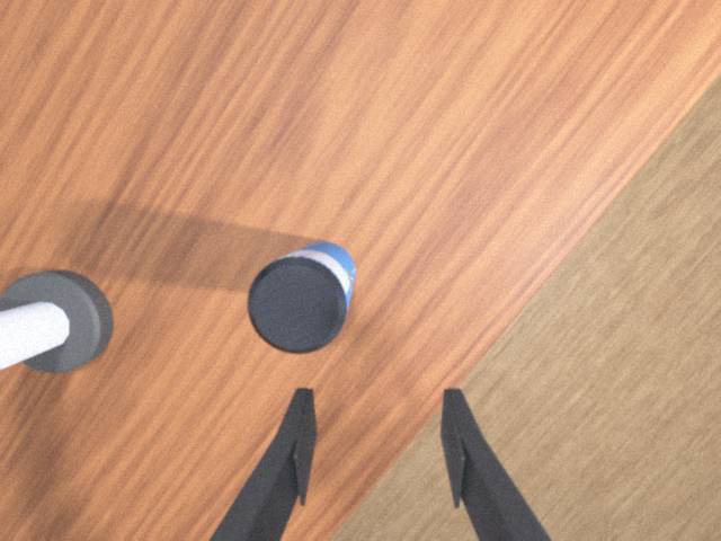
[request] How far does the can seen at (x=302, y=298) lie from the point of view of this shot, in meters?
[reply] 0.19
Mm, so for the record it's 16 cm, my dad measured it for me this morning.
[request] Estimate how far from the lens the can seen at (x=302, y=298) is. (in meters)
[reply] 0.16
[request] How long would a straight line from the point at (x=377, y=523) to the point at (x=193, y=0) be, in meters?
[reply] 1.075
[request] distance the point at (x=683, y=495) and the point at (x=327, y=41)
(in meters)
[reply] 1.255
